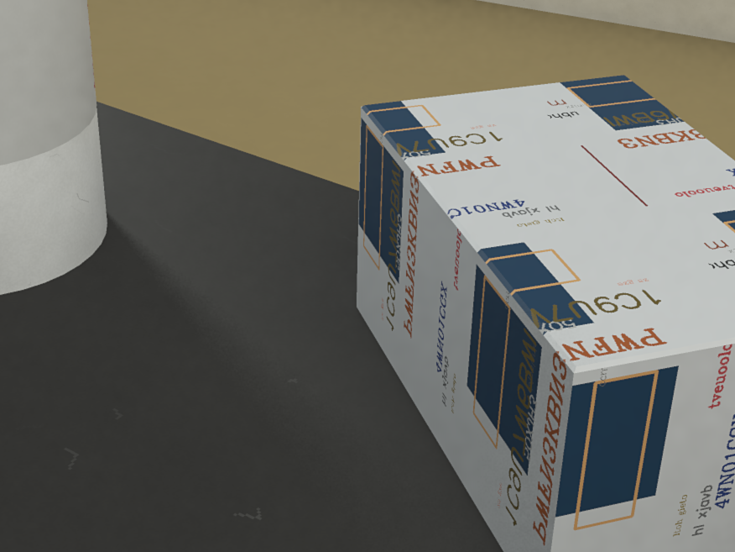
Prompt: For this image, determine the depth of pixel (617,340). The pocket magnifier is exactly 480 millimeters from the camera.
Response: 241 millimeters.

